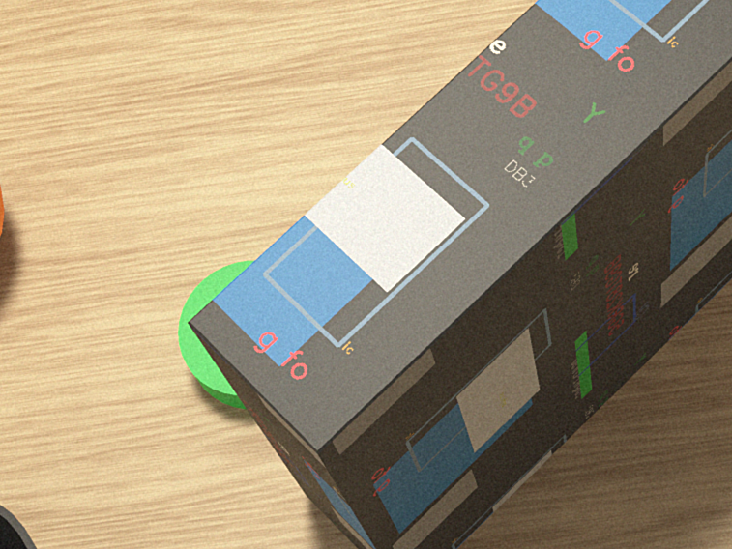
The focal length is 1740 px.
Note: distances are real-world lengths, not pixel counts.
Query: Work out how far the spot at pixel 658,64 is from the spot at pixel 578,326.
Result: 4.4 inches
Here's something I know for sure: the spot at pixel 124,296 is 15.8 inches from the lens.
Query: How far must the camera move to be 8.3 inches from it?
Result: 7.5 inches
